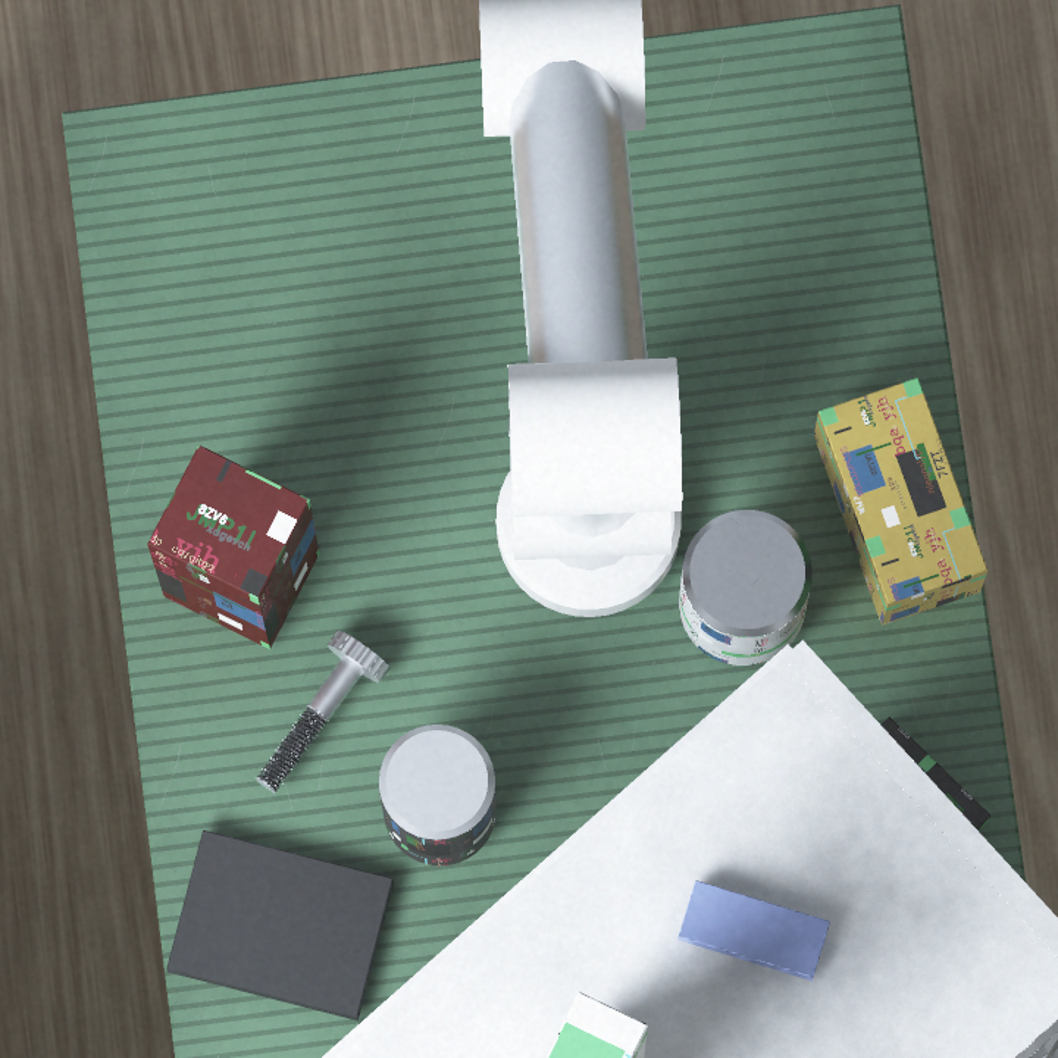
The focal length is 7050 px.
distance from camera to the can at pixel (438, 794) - 4 m
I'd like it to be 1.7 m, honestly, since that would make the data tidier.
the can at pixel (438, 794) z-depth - 4 m
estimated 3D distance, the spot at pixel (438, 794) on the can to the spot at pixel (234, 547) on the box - 0.18 m
